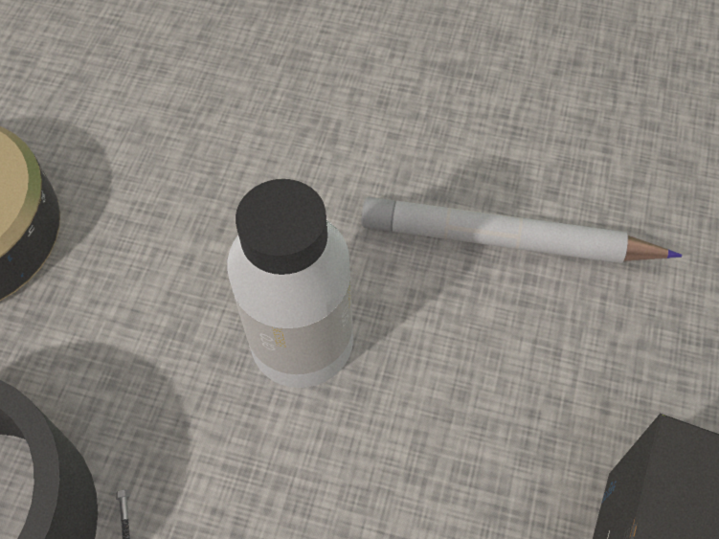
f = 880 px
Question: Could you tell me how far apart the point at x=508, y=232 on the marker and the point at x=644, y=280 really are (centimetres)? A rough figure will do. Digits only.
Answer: 7

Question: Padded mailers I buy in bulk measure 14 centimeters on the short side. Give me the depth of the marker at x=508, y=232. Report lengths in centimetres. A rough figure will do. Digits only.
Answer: 39

